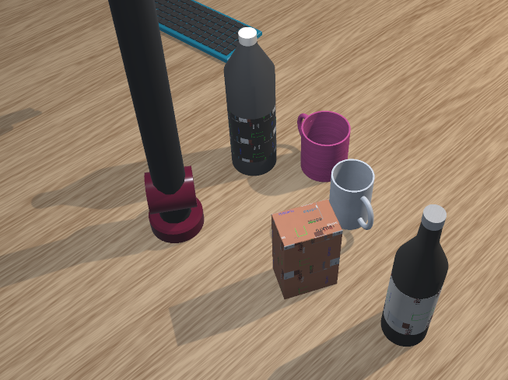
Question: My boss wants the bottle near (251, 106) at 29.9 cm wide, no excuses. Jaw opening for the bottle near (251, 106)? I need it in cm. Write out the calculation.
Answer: Depth ≈ 115.3 cm
Endpoints: (226, 101), (274, 100)
Size in the image = √((274 - 226)² + (101 - 100)²) = 48 px
Focal length ≈ 660 px
True size = depth · size in the image / focal length = 115.3 · 48 / 660 = 8.4 cm
